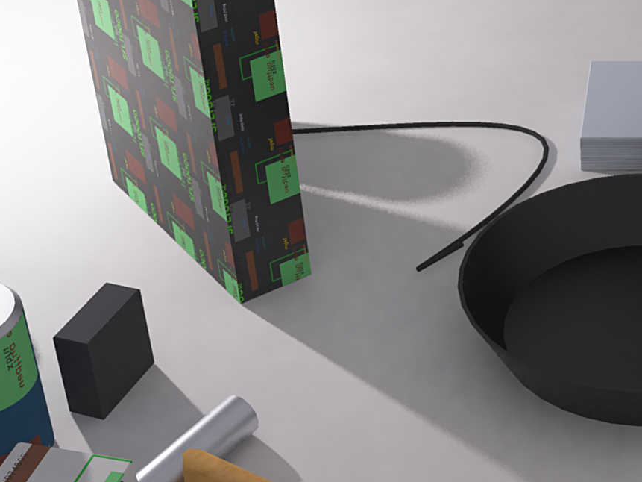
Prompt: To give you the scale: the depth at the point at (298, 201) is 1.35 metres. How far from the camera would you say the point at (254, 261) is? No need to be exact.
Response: 1.35 metres

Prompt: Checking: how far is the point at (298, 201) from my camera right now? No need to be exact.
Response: 1.35 metres

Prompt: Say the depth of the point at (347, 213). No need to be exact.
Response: 1.45 metres

